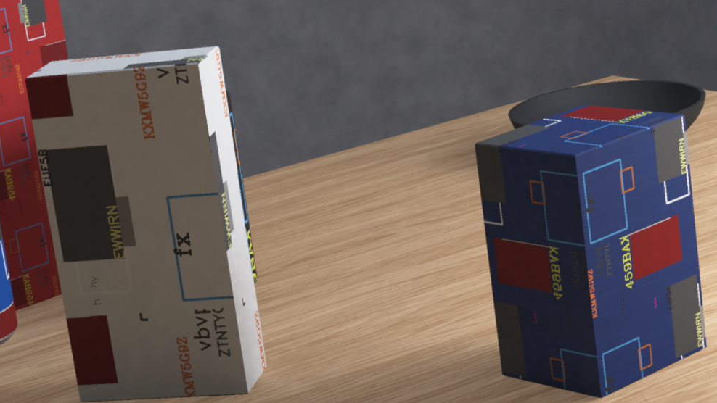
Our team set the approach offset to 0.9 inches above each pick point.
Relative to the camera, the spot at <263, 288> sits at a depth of 50.6 inches.
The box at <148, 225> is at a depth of 43 inches.
